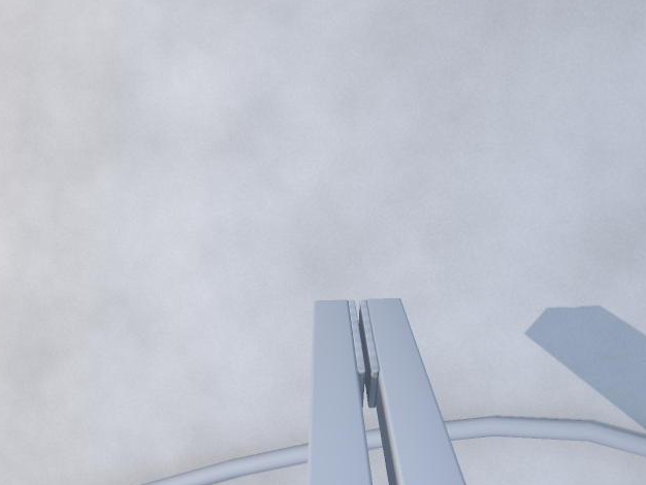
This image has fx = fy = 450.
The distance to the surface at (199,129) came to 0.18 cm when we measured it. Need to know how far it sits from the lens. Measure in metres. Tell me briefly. I think there's been a mix-up: it looks like 0.181 m, not 0.18 cm.
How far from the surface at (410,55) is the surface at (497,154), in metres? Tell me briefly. About 0.048 m, straight-line.
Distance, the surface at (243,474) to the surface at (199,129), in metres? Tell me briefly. Estimated: 0.133 m.
